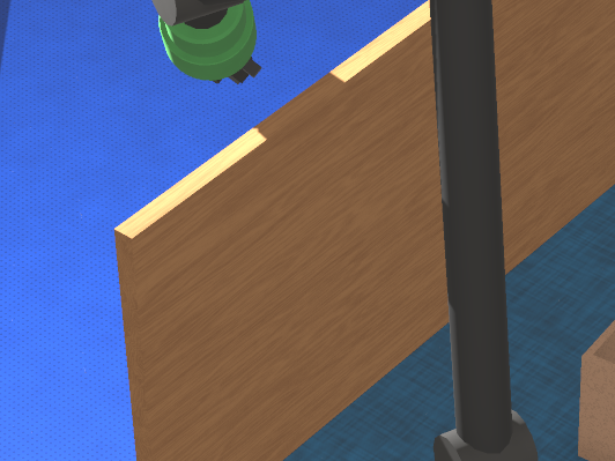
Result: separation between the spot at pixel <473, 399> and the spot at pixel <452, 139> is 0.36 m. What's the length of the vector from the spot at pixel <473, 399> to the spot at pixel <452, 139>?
0.36 m
